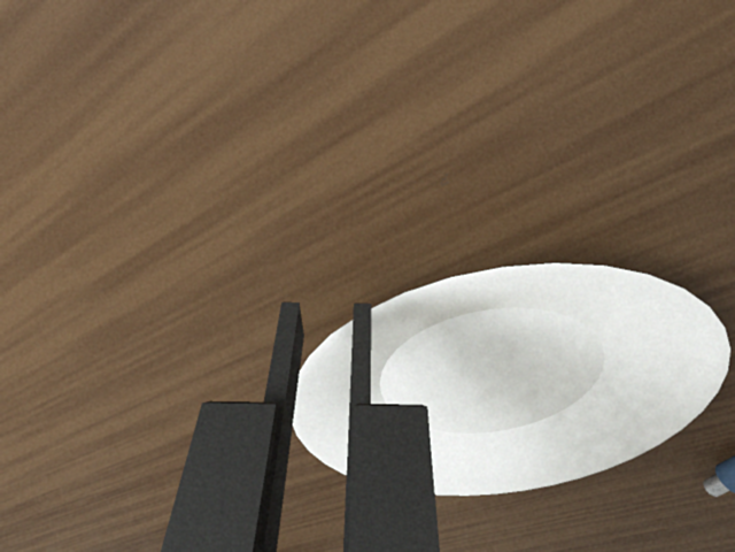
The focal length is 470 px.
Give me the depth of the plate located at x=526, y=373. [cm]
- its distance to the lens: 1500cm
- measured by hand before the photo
That 1500cm doesn't fit this picture. I'd estimate 18.6cm.
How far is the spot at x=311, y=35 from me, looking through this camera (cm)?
about 10.1cm
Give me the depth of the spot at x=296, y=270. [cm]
about 15cm
